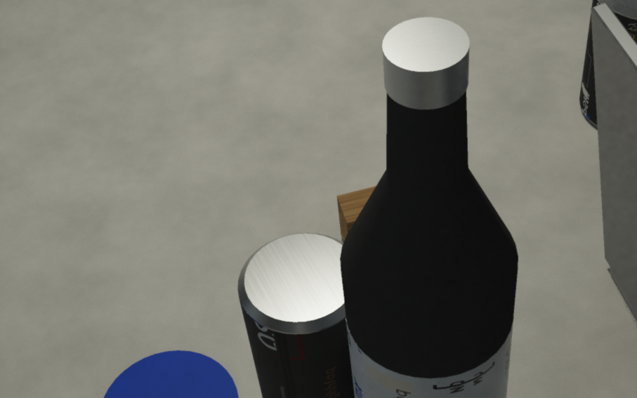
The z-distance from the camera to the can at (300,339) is 50.4 centimeters.
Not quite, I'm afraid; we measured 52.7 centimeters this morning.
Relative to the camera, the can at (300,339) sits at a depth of 52.7 centimeters.
